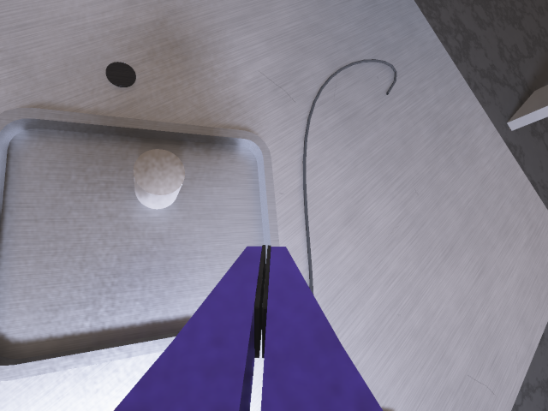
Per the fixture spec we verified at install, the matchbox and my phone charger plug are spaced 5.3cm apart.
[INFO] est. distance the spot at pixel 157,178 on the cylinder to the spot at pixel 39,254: 9.1cm.
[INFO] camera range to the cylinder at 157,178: 18.6cm.
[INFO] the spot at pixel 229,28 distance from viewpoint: 28.8cm.
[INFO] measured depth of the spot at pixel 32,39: 21.6cm.
